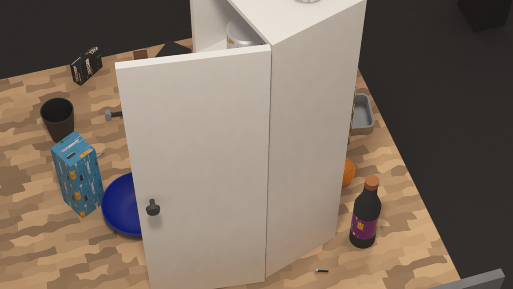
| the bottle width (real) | 0.06 m |
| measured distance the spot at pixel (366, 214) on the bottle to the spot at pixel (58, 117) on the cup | 0.81 m |
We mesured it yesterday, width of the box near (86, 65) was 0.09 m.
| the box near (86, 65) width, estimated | 0.09 m |
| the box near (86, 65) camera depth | 2.42 m |
